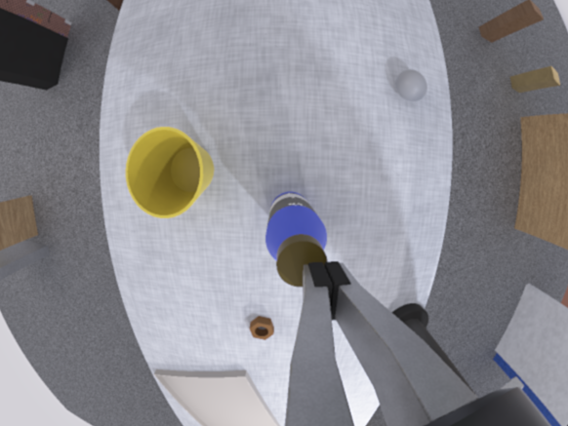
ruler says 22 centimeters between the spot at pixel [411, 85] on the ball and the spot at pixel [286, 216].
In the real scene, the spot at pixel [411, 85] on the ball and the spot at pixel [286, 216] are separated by 22 centimeters, point to point.
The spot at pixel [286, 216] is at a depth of 16.3 centimeters.
